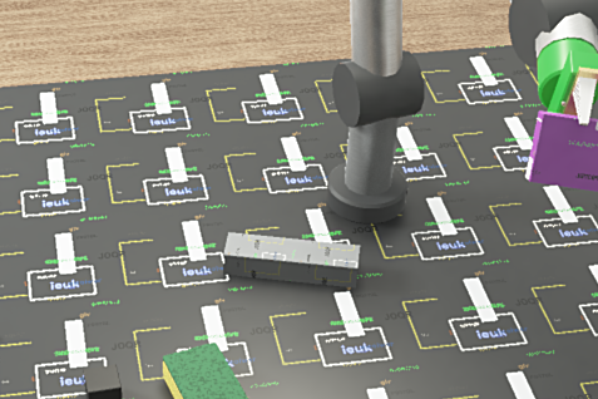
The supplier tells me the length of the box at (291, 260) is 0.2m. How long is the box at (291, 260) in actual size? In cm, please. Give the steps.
True span ≈ 20.0 cm (as stated)
So the length is 20.0 cm.
